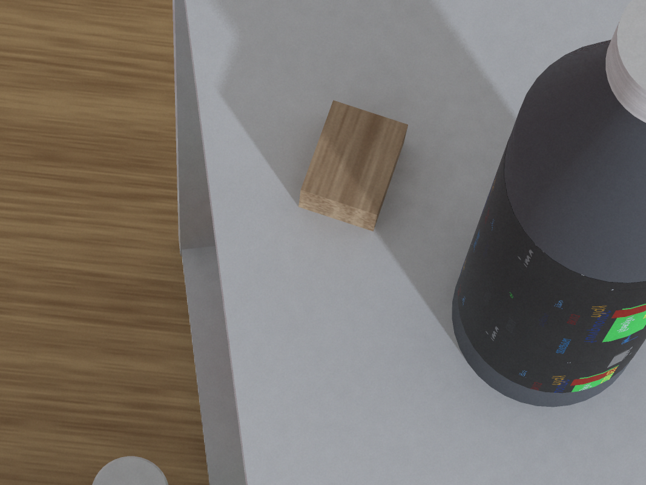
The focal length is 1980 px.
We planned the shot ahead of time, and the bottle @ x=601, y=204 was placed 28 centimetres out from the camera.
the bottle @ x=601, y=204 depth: 28 centimetres
